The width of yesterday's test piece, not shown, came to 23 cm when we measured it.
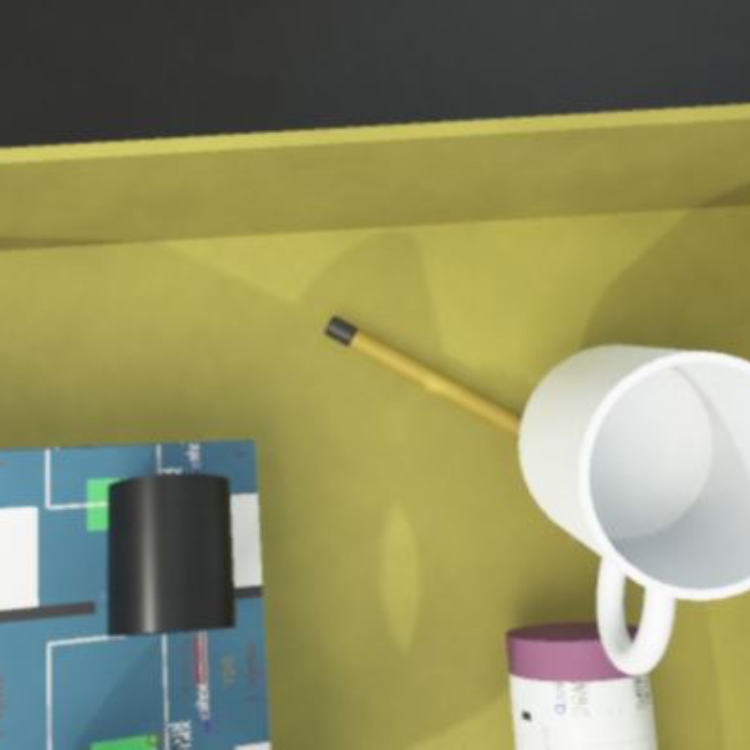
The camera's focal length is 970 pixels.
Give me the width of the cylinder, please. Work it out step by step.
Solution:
Depth ≈ 33.3 cm
Opposite edges: (107, 554), (232, 554)
Size in the image = 232 - 107 = 125 px
Real size = depth * size in the image / focal length = 33.3 * 125 / 970 = 4.3 cm
